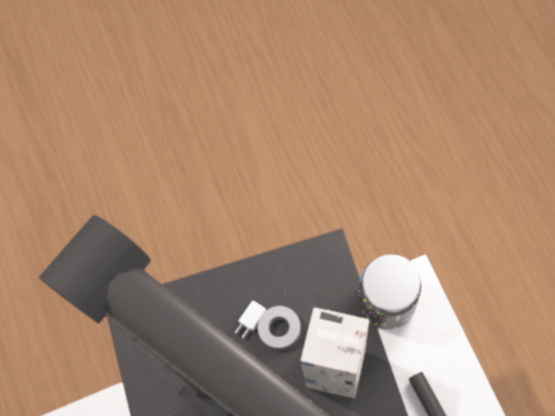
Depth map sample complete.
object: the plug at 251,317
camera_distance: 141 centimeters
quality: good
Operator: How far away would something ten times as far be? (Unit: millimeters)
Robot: 14100
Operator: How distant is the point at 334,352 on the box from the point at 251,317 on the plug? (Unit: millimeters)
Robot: 262
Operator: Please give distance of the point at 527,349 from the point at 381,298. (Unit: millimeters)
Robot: 976
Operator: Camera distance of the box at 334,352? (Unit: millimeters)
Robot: 1179
